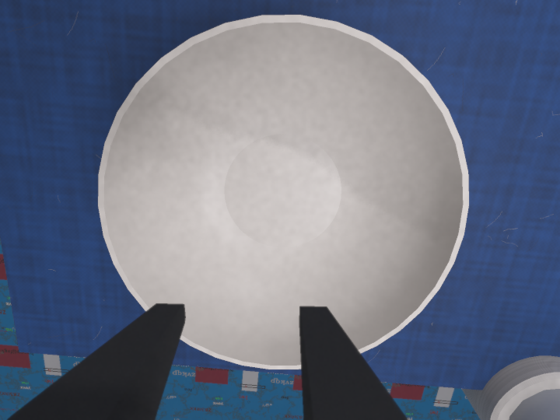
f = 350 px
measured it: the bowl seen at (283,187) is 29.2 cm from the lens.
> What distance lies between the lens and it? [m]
0.292m
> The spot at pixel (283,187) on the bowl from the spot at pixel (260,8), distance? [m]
0.135m
